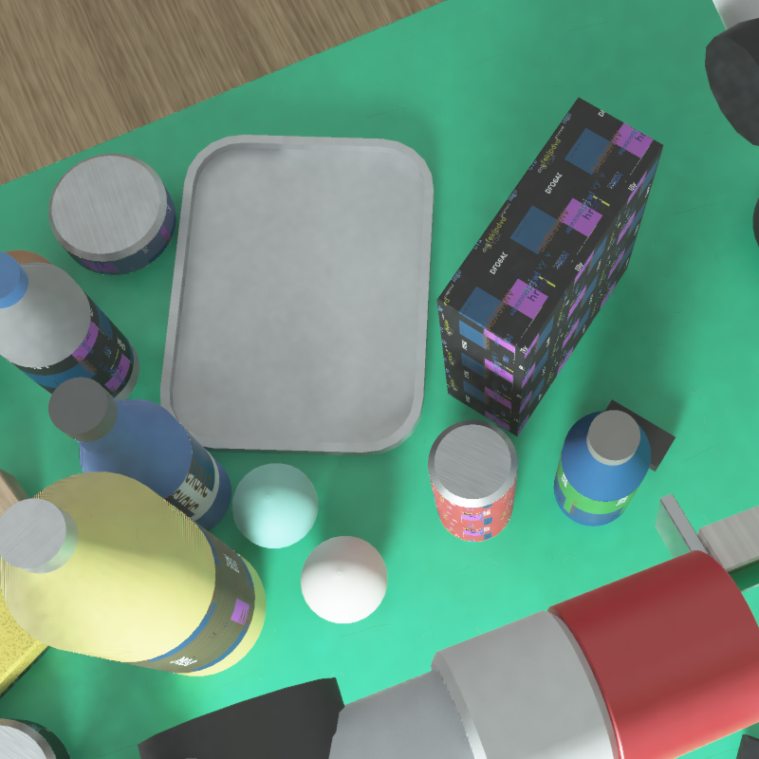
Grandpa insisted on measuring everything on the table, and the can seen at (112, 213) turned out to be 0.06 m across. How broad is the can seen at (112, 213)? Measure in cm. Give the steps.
Real size ≈ 6.0 cm (your figure)
No estimate is needed, so the answer is 6.0 cm.
